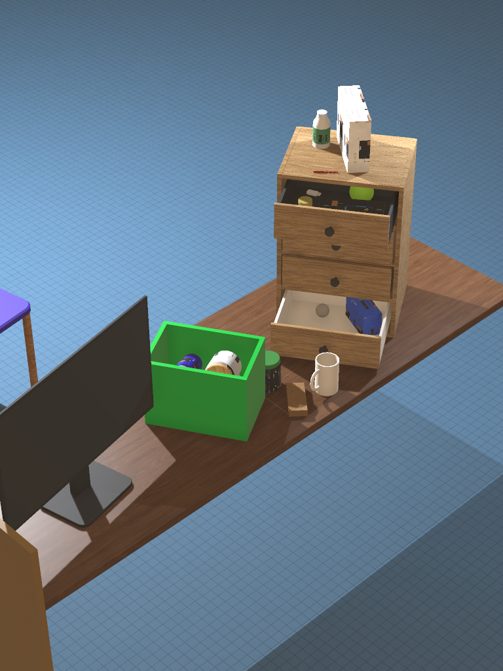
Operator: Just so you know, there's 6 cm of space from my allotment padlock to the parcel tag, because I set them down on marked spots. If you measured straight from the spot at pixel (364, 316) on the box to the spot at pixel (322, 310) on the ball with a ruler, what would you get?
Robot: About 16 cm.
